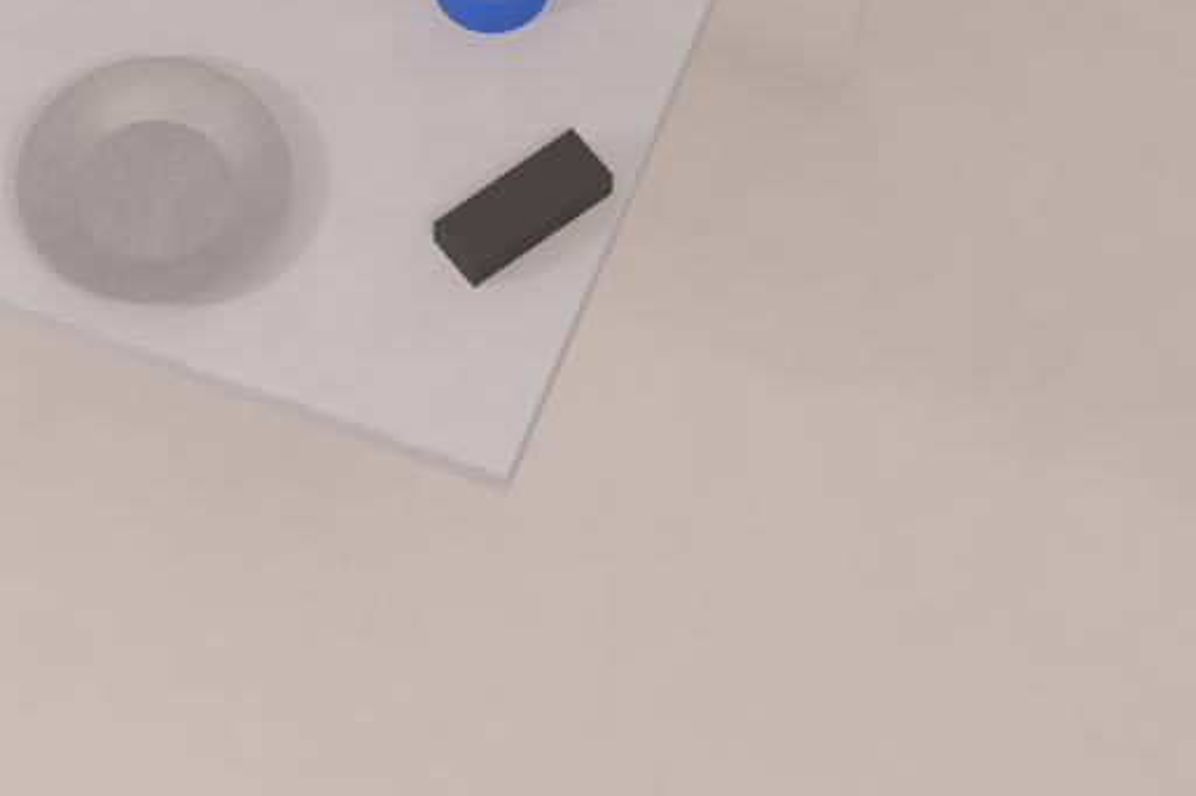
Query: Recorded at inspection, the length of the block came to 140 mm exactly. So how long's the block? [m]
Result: 0.14
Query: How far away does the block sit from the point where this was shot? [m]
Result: 4.77
